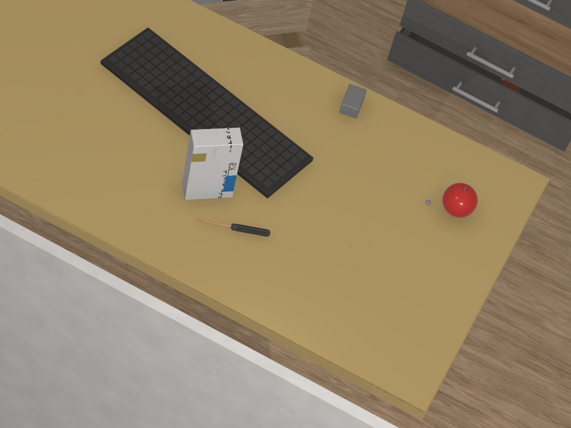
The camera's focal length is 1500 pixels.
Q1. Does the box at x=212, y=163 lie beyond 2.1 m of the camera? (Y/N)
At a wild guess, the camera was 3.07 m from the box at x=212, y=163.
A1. Y

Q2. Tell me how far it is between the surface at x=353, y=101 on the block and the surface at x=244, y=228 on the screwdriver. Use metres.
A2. 0.37 m

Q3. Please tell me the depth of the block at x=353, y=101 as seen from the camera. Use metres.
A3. 2.89 m

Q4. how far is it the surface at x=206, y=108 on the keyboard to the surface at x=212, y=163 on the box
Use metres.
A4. 0.22 m

